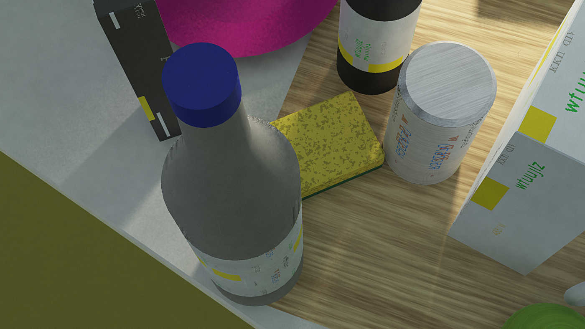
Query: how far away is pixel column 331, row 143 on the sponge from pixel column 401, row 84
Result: ~4 inches
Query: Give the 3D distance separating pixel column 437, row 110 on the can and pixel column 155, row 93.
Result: They're about 8 inches apart.
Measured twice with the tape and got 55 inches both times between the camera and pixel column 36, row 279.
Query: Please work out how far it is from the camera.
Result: The camera is 55 inches from pixel column 36, row 279.
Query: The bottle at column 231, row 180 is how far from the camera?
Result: The depth is 13 inches.
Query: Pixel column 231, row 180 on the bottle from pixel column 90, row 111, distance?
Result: It comes to 12 inches.
